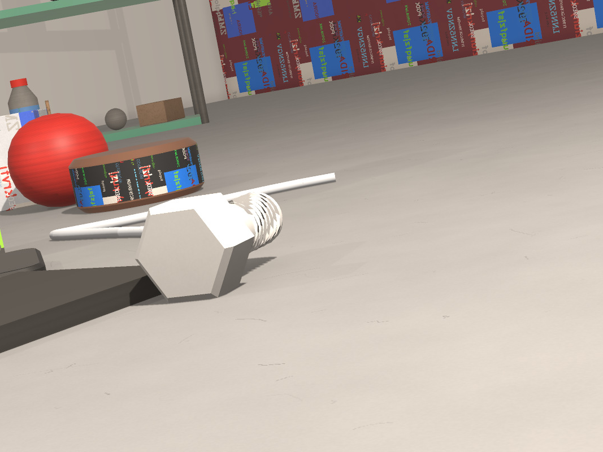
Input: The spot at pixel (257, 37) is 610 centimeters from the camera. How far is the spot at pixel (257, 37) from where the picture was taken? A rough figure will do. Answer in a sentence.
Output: In camera coordinates, the spot at pixel (257, 37) has a depth of 610 centimeters.
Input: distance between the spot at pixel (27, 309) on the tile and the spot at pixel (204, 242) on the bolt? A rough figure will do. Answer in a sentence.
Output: In the real scene, the spot at pixel (27, 309) on the tile and the spot at pixel (204, 242) on the bolt are separated by 8 centimeters, point to point.
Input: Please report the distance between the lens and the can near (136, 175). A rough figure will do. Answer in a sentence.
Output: The range from the camera to the can near (136, 175) is 99 centimeters.
